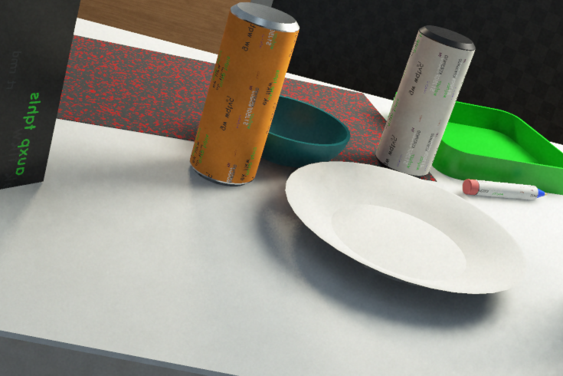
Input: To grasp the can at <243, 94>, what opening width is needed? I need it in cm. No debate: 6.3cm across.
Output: 6.3
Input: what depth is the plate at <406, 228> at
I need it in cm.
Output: 81
